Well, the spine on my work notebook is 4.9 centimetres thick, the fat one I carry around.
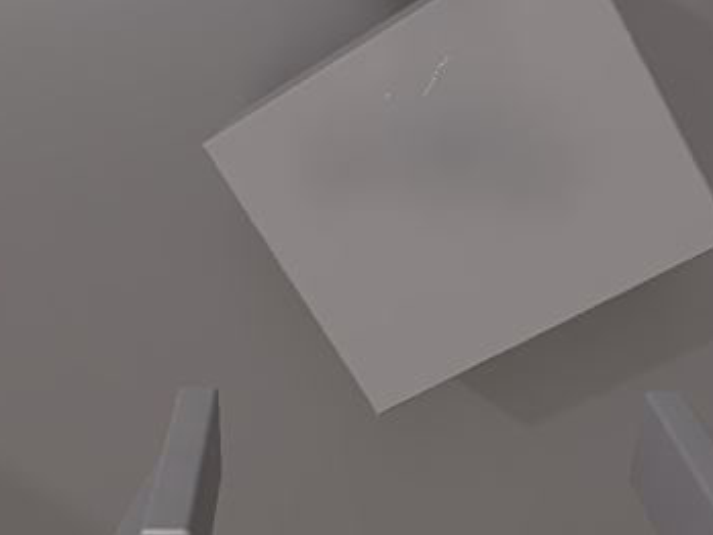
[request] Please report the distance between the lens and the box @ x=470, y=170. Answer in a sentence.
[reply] Seen from the camera, the box @ x=470, y=170 lies at a depth of 23.1 centimetres.
